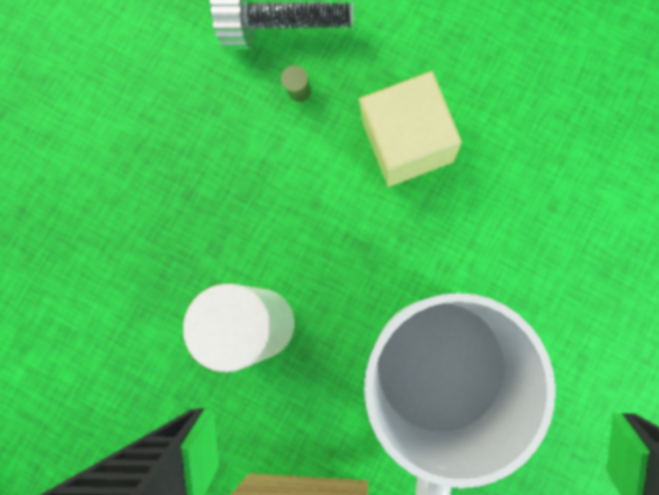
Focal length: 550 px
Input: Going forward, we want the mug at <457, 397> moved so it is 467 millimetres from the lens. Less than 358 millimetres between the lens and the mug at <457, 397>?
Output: yes
